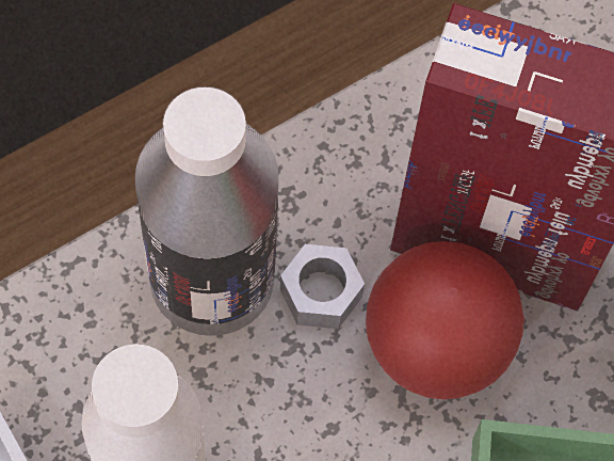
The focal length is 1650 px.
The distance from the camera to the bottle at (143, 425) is 57 cm.
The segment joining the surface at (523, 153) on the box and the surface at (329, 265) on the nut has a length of 14 cm.
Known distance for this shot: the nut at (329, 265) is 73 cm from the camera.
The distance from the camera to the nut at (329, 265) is 73 cm.
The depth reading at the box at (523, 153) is 62 cm.
